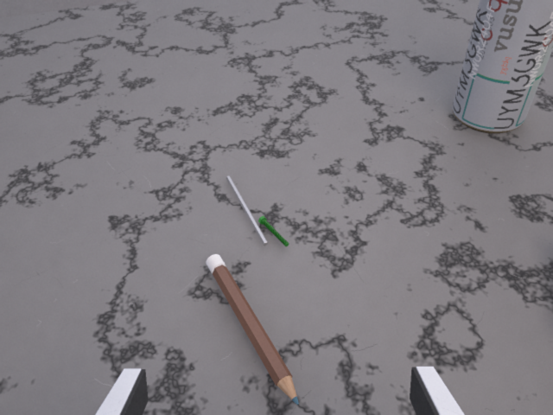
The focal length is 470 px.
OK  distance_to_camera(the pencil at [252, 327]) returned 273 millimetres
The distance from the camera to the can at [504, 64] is 364 millimetres.
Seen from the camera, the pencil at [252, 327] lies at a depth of 273 millimetres.
